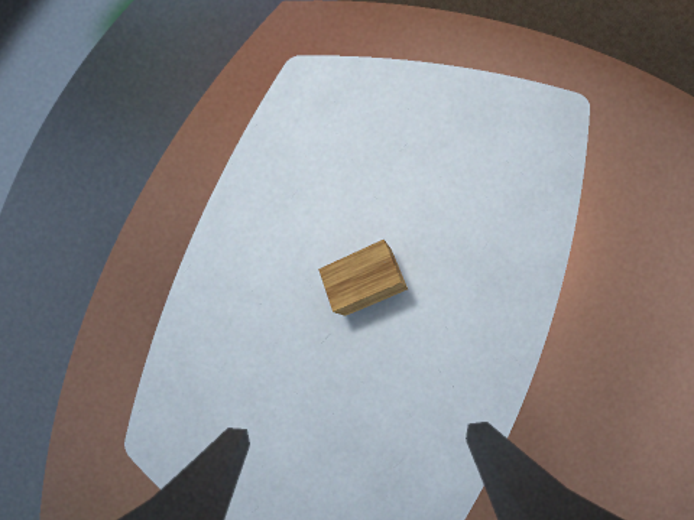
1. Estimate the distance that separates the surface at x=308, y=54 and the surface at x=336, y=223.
26.8 centimeters
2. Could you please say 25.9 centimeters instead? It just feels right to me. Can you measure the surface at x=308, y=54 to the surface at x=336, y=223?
26.8 centimeters
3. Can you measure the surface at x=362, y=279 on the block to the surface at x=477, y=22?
36 centimeters
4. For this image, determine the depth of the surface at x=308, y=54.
42.3 centimeters
